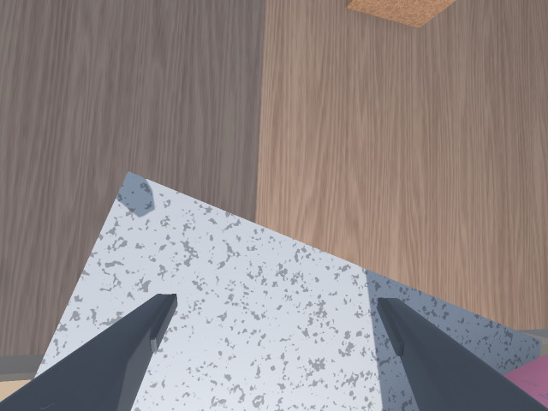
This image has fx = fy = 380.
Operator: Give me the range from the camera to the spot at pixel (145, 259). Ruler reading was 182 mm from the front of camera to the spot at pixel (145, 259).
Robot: You said it's 182 mm.
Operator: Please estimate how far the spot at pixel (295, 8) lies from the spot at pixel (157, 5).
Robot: 509 mm
